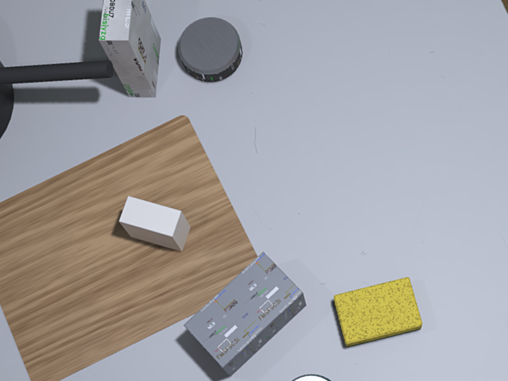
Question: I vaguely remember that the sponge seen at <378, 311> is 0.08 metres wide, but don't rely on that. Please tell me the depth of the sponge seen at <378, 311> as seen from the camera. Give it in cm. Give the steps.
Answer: True size ≈ 6.5 cm
Endpoints: (371, 286), (384, 338)
Size in the image = √((384 - 371)² + (338 - 286)²) = 54 px
Focal length ≈ 1040 px
Depth = focal length × true size / size in the image = 1040 × 6.5 / 54 = 125.2 cm
